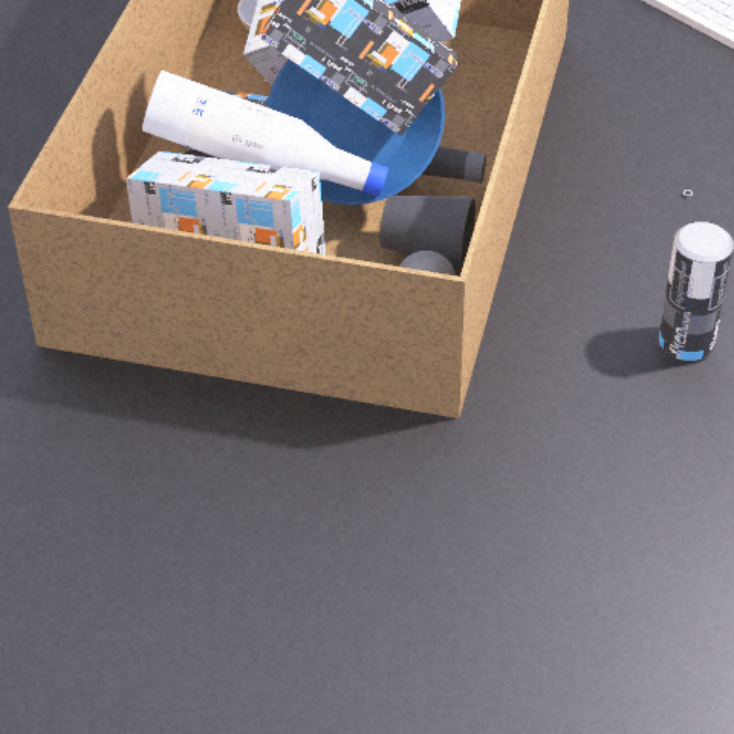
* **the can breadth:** 5 centimetres.
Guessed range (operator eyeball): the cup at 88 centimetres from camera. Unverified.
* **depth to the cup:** 166 centimetres.
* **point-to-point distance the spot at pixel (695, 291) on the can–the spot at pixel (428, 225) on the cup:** 27 centimetres.
